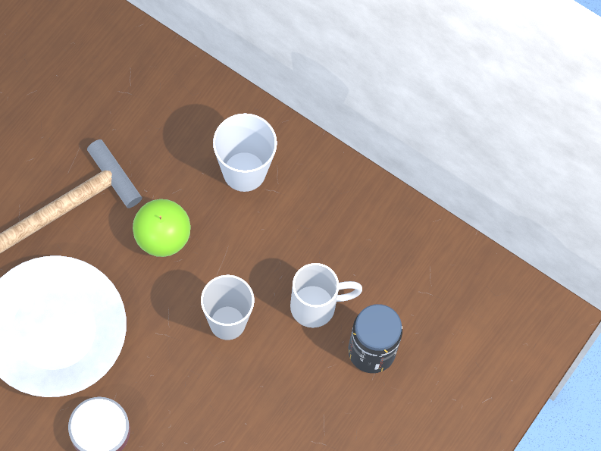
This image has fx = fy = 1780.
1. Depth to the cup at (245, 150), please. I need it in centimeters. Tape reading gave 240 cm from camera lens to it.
240 cm
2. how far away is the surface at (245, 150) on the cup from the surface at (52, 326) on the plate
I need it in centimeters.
35 cm
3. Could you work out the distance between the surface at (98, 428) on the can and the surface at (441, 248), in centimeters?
51 cm
